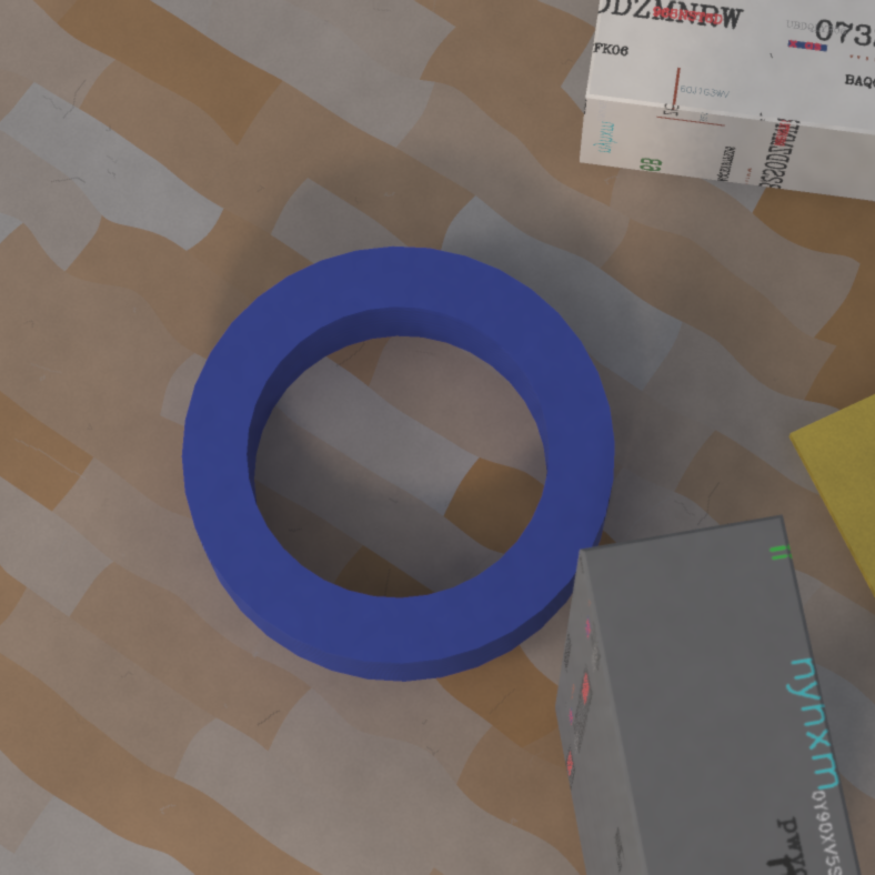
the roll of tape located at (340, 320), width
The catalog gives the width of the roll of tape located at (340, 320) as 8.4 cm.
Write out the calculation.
Physical span = 8.4 cm, as given
So the width is 8.4 cm.
